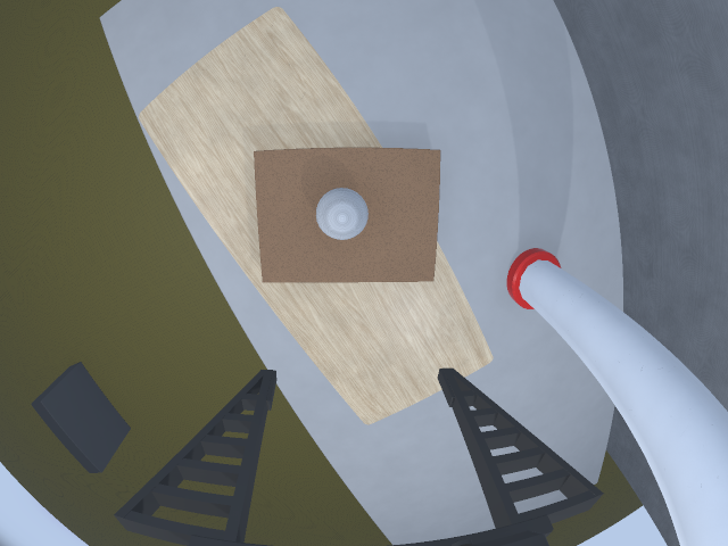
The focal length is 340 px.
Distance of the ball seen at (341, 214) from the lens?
around 33.3 centimetres
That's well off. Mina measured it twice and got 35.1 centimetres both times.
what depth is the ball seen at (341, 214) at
35.1 centimetres
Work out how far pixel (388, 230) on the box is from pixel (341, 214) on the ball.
around 8.8 centimetres
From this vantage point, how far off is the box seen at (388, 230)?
around 42.1 centimetres
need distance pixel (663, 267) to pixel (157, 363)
around 188.5 centimetres
